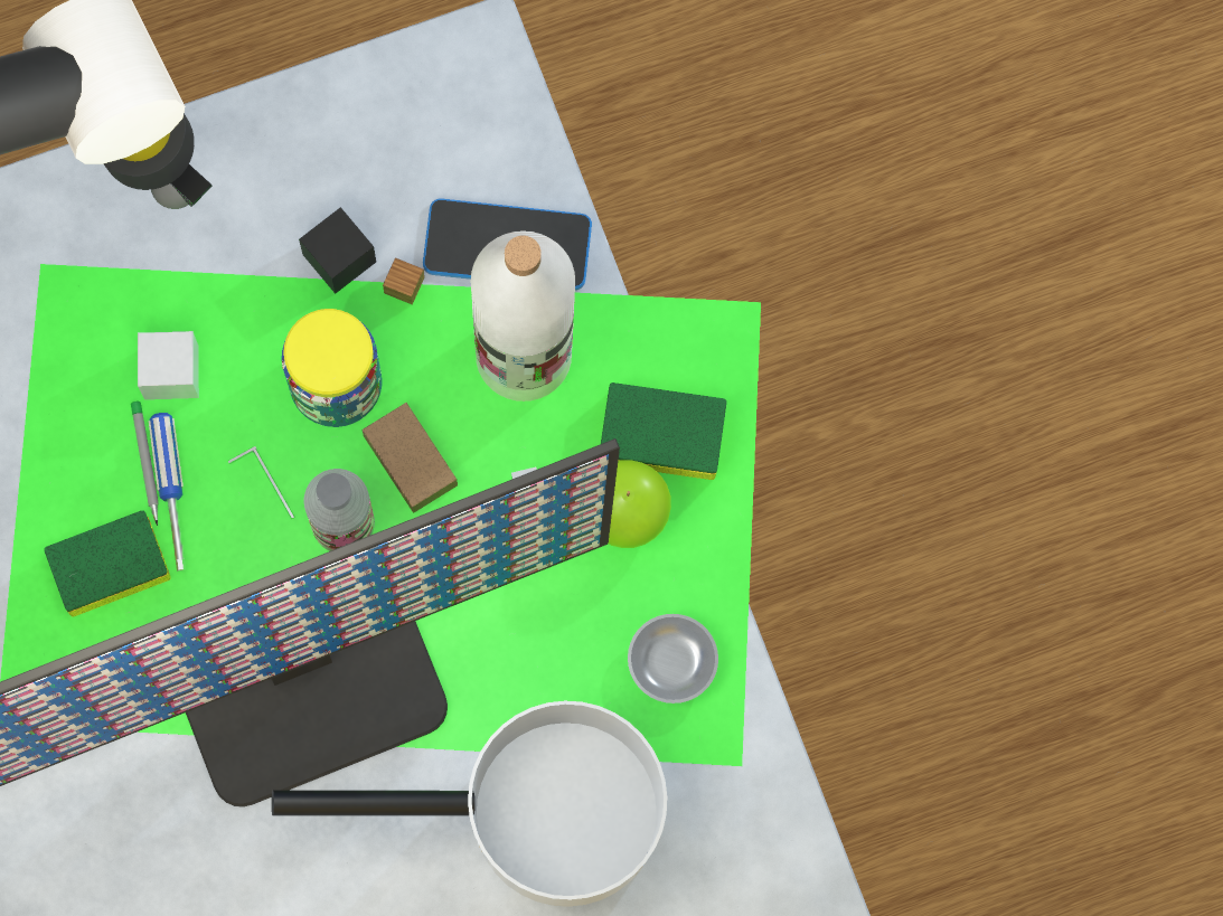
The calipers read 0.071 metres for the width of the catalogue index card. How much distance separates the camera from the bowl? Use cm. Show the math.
True size ≈ 8.0 cm
Opposite edges: (628, 658), (717, 658)
Size in pixels = 717 - 628 = 89 px
Focal length ≈ 3030 px
Distance from the camera = focal length * true size / size in pixels = 3030 * 8.0 / 89 = 272.4 cm
